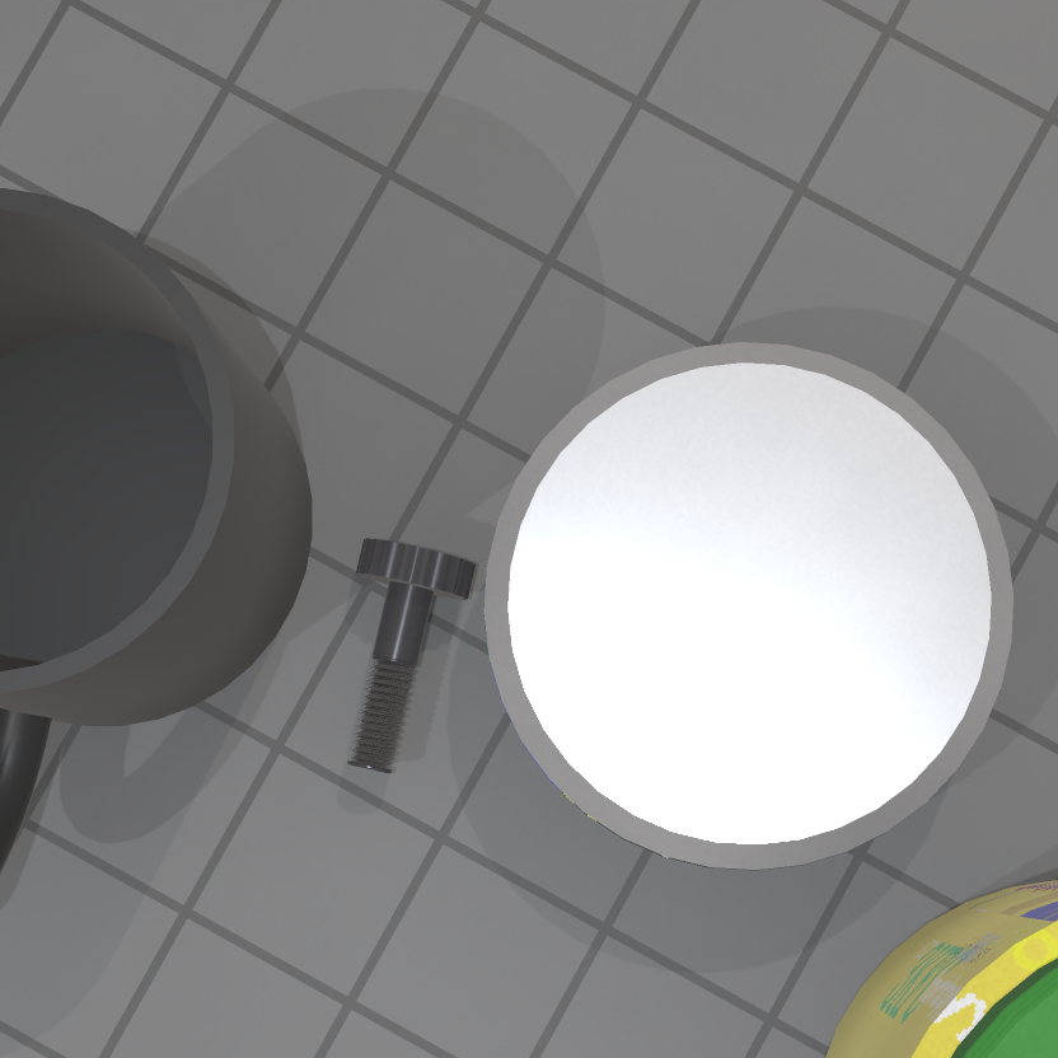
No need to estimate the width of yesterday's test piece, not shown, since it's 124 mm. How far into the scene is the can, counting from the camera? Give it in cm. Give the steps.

Real size ~ 8.4 cm
Opposite edges: (512, 723), (983, 488)
Size in the image = sqrt((983 - 512)**2 + (723 - 488)**2) = 526 px
Focal length ~ 3130 px
Depth = focal length * real size / size in the image = 3130 * 8.4 / 526 = 50.0 cm
